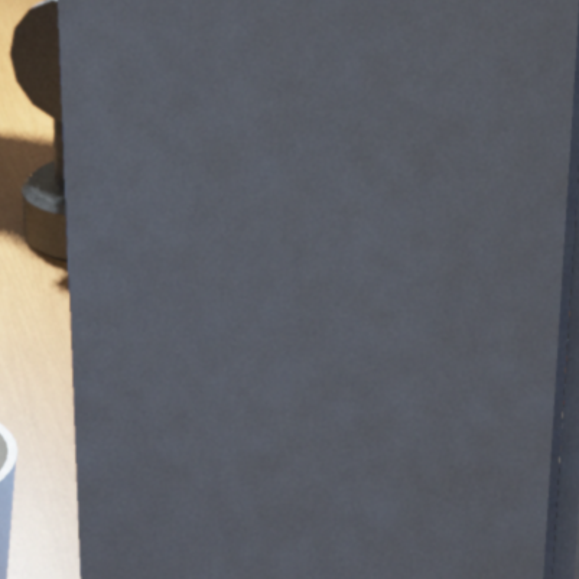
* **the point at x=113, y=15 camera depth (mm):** 616
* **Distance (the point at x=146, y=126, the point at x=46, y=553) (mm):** 363
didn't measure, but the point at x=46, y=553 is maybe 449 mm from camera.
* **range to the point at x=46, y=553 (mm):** 945
